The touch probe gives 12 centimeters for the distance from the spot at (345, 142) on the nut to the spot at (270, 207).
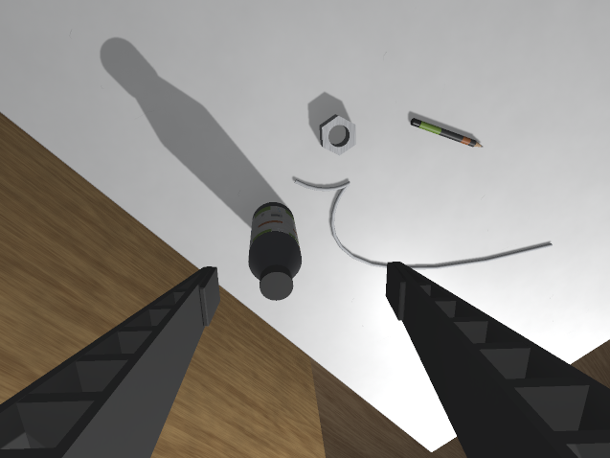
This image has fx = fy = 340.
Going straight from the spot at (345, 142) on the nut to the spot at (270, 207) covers 12 centimeters.
